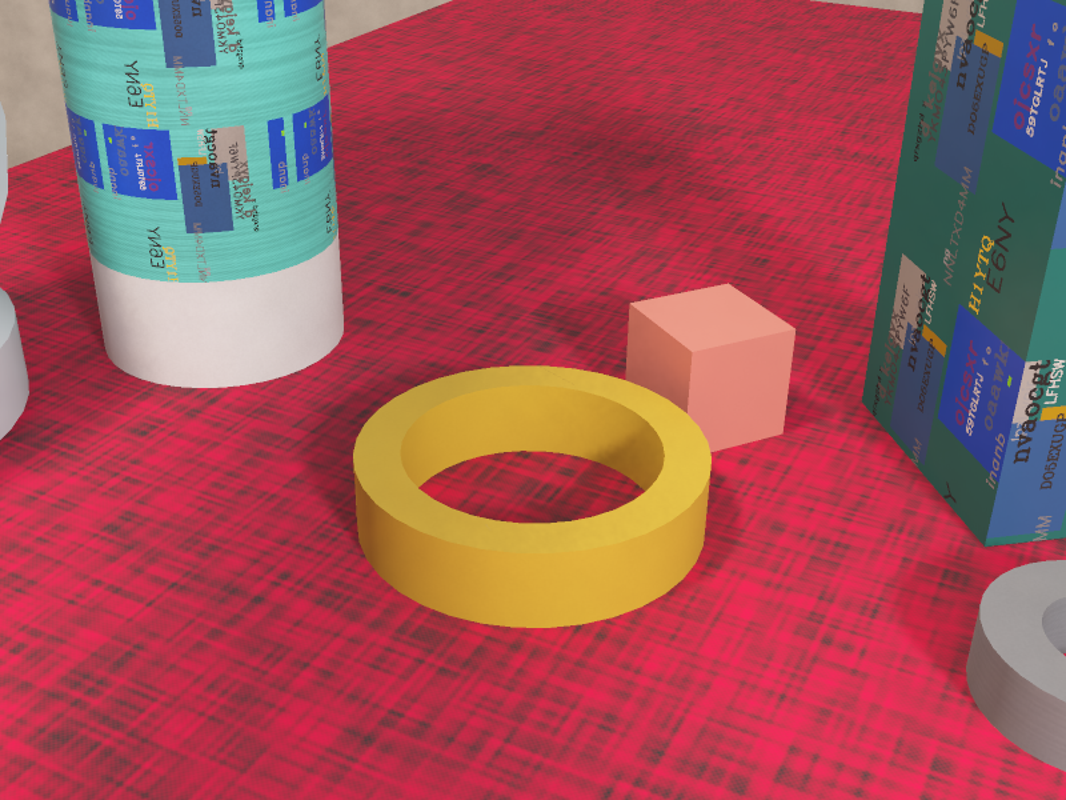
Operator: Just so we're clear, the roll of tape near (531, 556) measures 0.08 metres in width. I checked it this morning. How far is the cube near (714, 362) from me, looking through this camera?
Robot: 0.339 metres
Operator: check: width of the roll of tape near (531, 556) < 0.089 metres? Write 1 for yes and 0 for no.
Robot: 1
